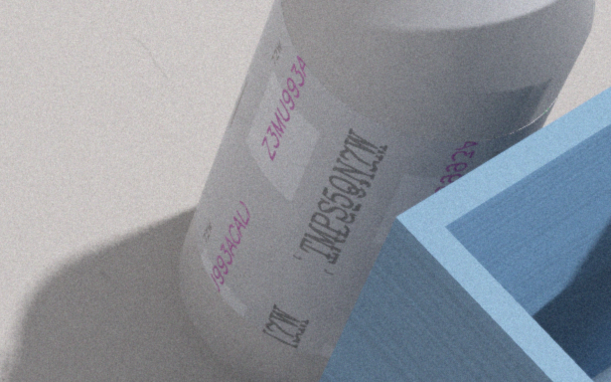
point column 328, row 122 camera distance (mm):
494
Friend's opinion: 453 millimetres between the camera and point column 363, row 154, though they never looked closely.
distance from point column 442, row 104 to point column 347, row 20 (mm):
21
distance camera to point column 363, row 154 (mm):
495
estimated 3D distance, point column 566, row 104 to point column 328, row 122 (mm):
130
